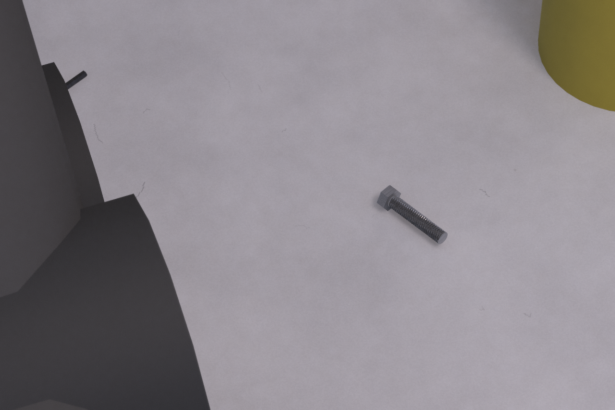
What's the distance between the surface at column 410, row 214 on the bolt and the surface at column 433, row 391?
Going straight from the surface at column 410, row 214 on the bolt to the surface at column 433, row 391 covers 83 mm.
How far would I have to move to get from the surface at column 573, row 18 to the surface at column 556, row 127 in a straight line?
Taking depth into account, the surface at column 573, row 18 and the surface at column 556, row 127 are 51 mm apart.
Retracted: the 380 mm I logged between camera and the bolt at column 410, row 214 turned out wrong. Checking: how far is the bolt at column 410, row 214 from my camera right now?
The camera sees the bolt at column 410, row 214 at a depth of 756 mm.
